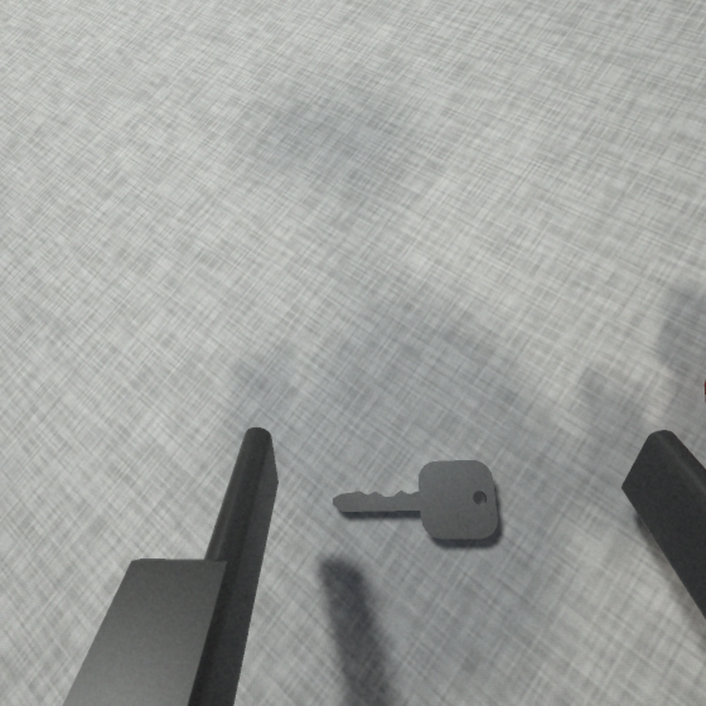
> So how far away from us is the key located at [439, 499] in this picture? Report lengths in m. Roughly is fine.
About 0.13 m
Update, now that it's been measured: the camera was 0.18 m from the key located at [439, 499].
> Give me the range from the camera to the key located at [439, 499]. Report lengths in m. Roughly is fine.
0.18 m
